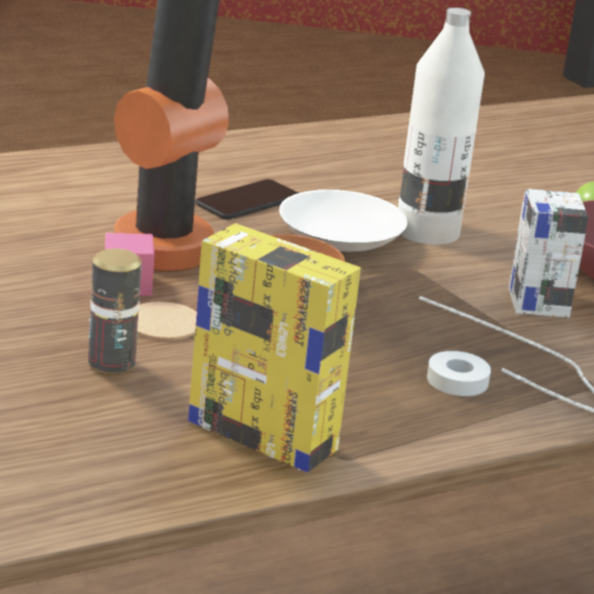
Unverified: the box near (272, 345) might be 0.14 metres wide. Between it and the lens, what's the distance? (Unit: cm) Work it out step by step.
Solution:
Actual size ≈ 16.3 cm
Opposite edges: (194, 338), (349, 357)
Apparent size = sqrt((349 - 194)^2 + (357 - 338)^2) = 156 px
Focal length ≈ 1630 px
Distance from the camera = focal length * actual size / apparent size = 1630 * 16.3 / 156 = 170.3 cm
